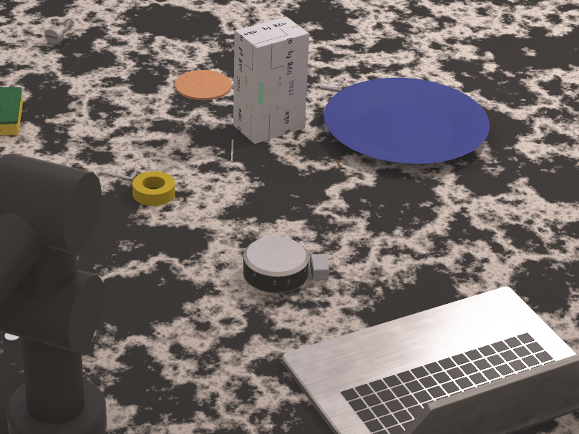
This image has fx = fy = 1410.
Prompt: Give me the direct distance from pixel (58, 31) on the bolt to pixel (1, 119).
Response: around 0.3 m

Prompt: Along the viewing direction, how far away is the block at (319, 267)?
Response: around 1.8 m

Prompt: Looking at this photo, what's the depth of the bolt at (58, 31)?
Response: around 2.3 m

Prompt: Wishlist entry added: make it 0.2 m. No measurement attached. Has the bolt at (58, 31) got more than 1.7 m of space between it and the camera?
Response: yes

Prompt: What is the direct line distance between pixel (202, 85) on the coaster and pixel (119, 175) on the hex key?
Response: around 0.3 m

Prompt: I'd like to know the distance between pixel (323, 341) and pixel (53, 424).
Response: around 0.4 m

